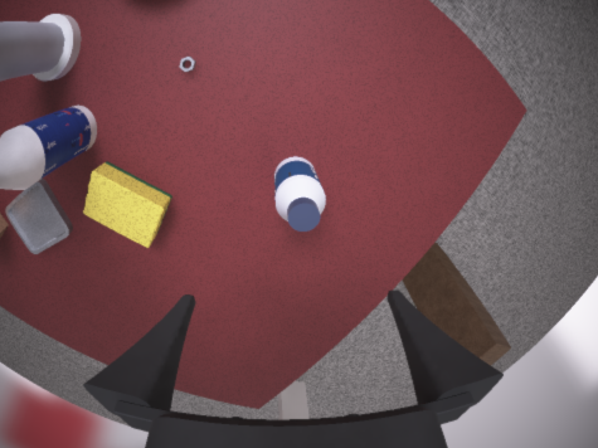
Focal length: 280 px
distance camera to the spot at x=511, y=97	303 mm
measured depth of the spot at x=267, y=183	347 mm
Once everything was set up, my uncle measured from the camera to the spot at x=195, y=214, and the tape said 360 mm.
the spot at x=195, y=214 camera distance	360 mm
